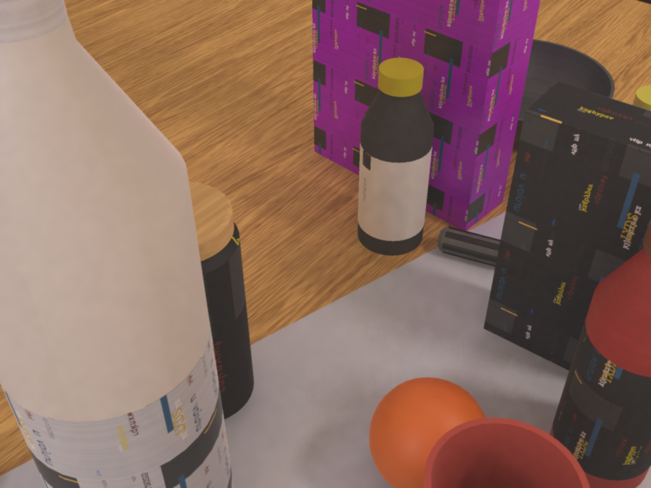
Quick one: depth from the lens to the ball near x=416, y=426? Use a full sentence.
Measured from the camera, the ball near x=416, y=426 is 15.8 in away.

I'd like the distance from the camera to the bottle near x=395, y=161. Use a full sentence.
The z-distance from the camera to the bottle near x=395, y=161 is 21.2 in.

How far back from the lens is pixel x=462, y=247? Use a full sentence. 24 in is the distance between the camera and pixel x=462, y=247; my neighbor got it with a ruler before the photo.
Pixel x=462, y=247 sits 24 in from the camera.

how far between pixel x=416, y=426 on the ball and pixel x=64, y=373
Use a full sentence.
The Euclidean distance from pixel x=416, y=426 on the ball to pixel x=64, y=373 measures 8.1 in.

